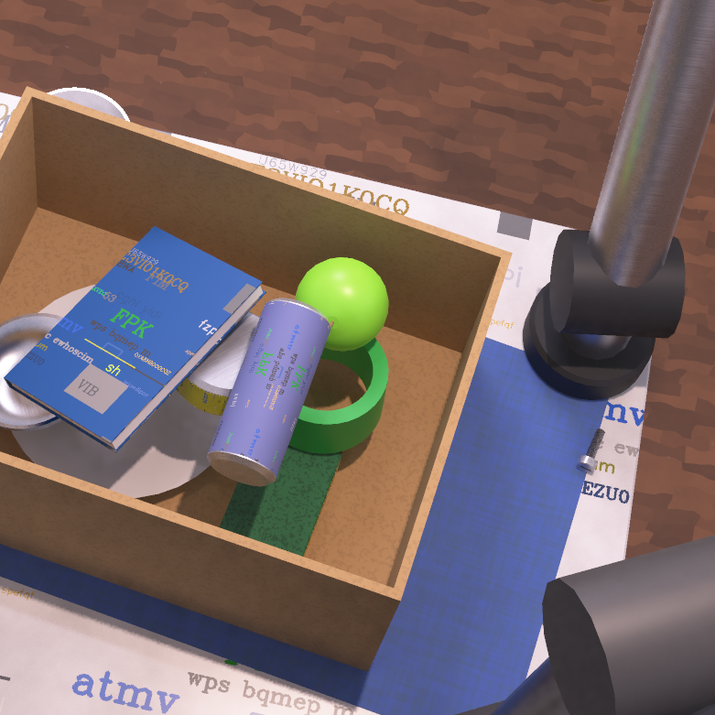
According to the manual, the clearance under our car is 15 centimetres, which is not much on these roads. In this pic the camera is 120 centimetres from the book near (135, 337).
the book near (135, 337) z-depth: 120 centimetres
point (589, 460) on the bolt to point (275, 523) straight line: 23.9 centimetres
